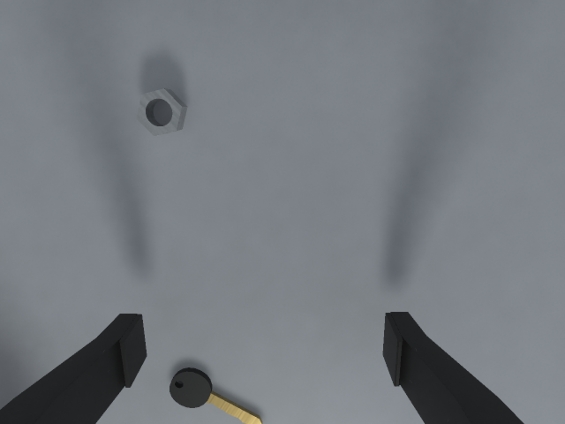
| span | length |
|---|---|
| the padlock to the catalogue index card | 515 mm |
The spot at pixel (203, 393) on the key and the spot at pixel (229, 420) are 21 mm apart.
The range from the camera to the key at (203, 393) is 194 mm.
